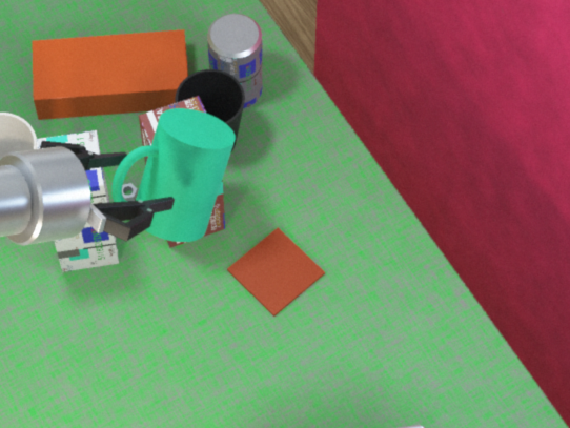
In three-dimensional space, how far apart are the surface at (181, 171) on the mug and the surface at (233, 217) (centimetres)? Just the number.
42
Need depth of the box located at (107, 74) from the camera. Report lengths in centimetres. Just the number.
192
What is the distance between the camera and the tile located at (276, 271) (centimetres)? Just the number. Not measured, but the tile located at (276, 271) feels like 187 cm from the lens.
184
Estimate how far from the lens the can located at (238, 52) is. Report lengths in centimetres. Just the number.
185
